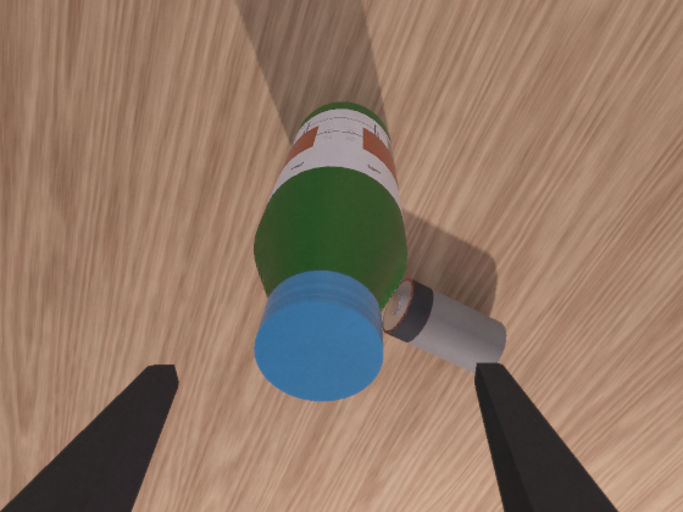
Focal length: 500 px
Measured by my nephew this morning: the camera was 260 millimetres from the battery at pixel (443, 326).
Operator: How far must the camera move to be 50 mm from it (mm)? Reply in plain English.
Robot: It works out to 210 mm.
